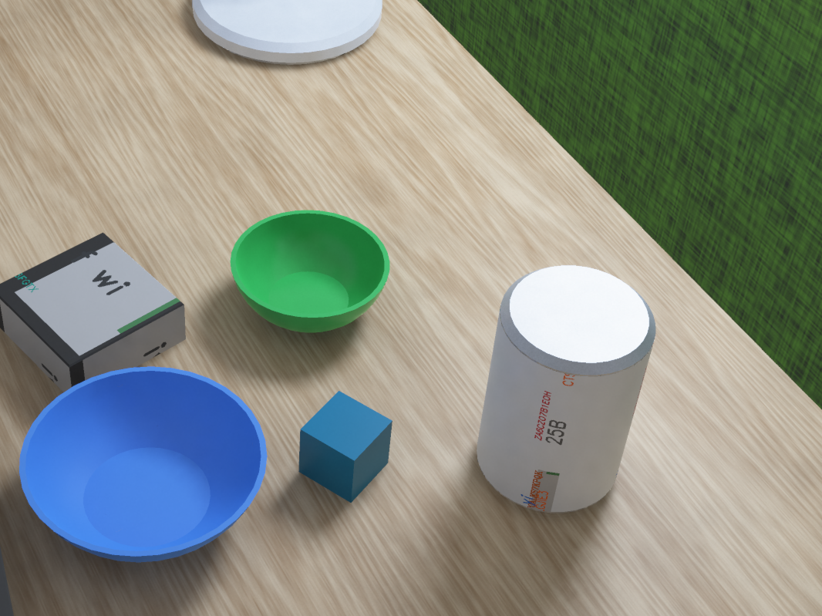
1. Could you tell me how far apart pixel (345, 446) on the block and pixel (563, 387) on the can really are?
Approximately 4.6 in.
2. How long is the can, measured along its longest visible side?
My estimate is 5 in.
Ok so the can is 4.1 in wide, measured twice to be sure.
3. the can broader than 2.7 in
Yep.
